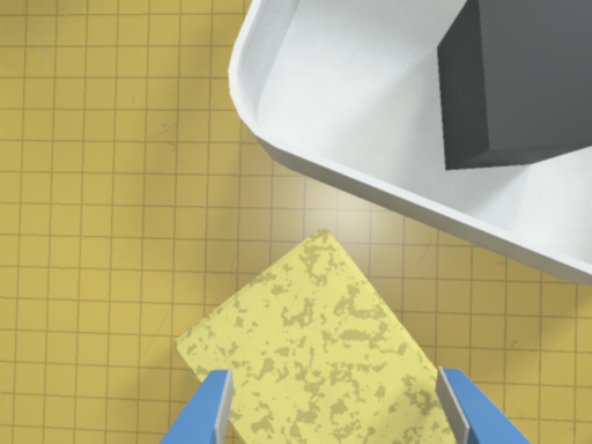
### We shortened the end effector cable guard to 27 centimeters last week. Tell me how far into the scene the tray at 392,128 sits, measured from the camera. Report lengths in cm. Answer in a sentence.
Measured from the camera, the tray at 392,128 is 17.7 cm away.

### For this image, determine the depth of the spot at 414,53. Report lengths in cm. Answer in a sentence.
The camera depth at the spot at 414,53 is 17.7 cm.

